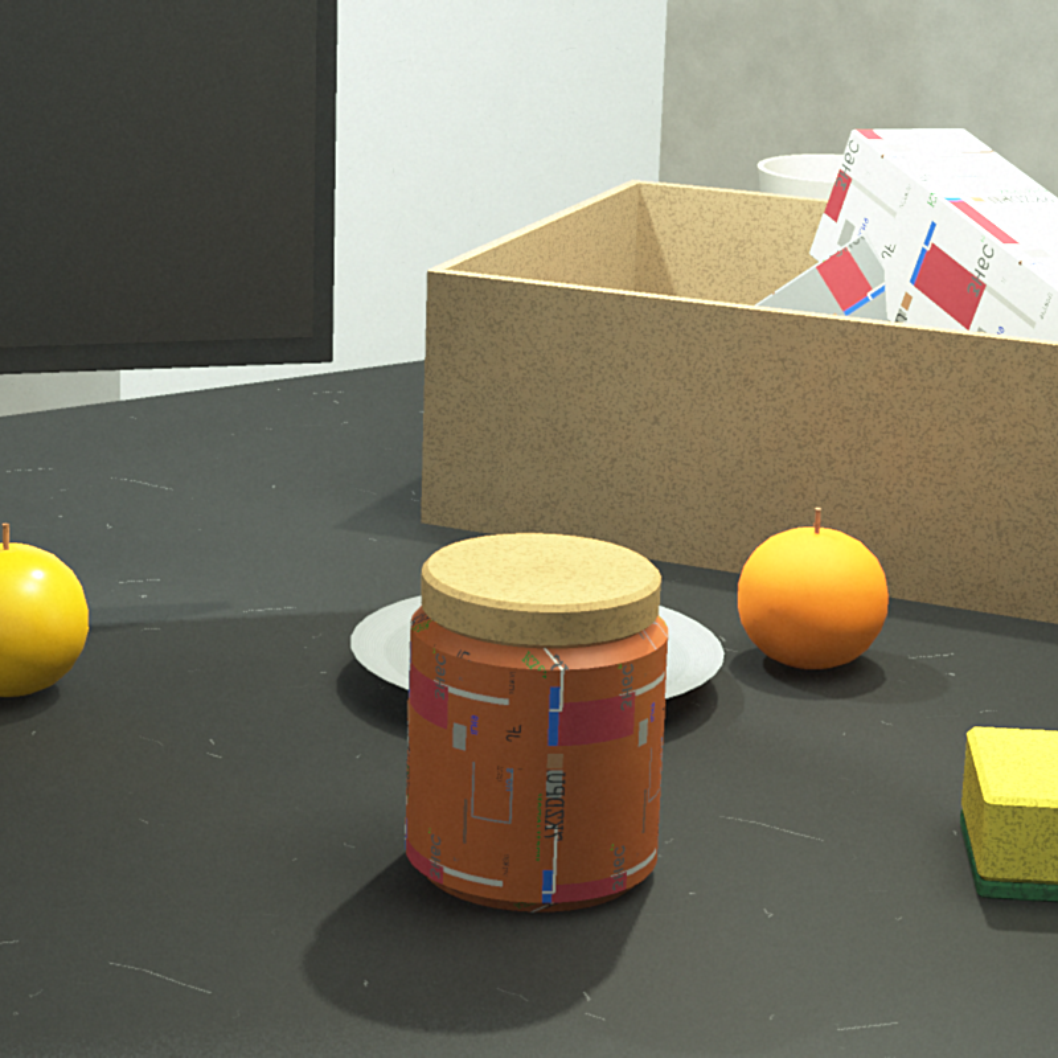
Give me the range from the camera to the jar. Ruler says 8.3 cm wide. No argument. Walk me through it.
Real size = 8.3 cm (from the question)
Edges: (408, 718), (663, 727)
Size in pixels = √((663 - 408)² + (727 - 718)²) = 255 px
Focal length ≈ 2900 px
Distance = focal length × real size / size in pixels = 2900 × 8.3 / 255 = 94.4 cm
